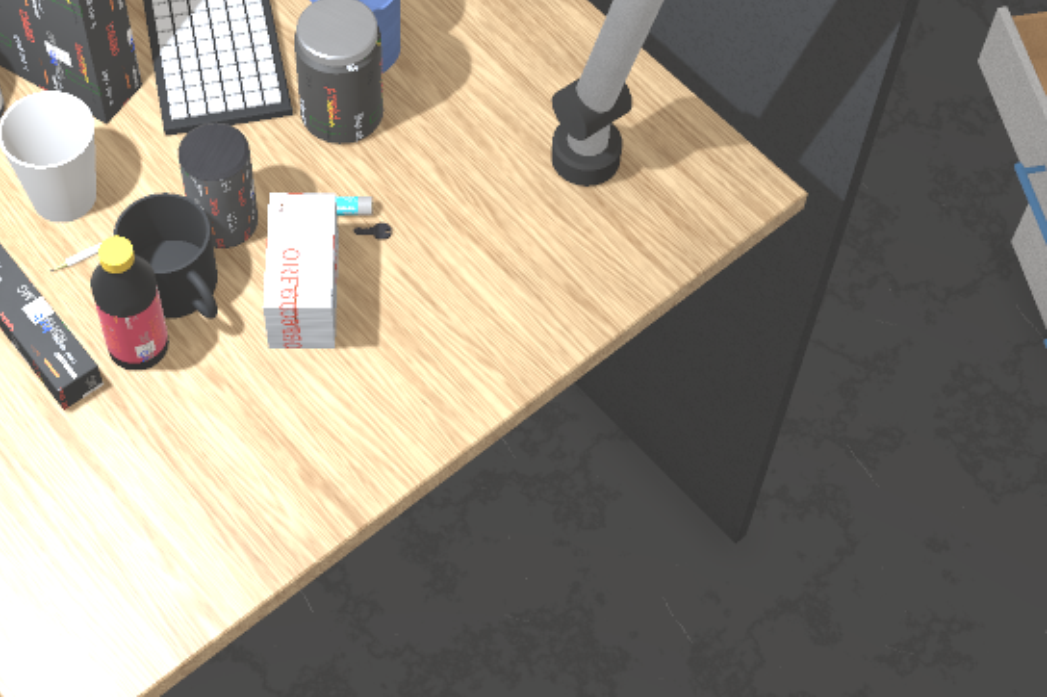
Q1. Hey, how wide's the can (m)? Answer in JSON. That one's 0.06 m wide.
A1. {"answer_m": 0.06}

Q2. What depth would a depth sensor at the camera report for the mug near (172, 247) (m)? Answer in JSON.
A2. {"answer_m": 1.77}

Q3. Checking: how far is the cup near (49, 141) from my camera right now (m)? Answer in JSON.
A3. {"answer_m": 1.78}

